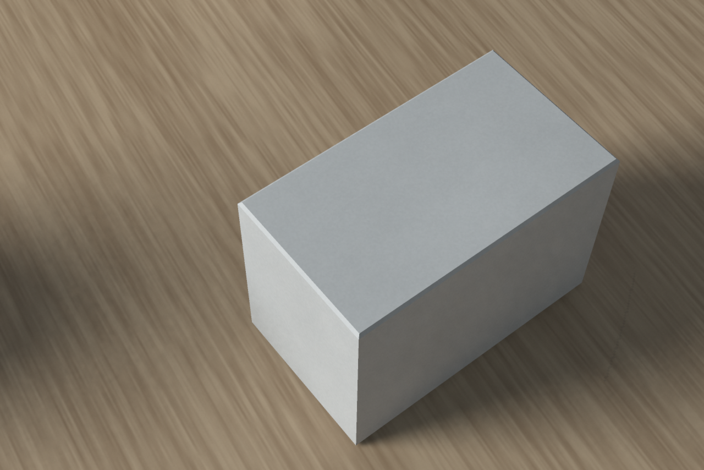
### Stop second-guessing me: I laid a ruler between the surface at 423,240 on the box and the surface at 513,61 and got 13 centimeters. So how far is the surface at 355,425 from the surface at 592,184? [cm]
8.5 centimeters

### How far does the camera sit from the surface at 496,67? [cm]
30.9 centimeters

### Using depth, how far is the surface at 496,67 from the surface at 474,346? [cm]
7.4 centimeters

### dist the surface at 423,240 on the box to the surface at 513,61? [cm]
13 centimeters

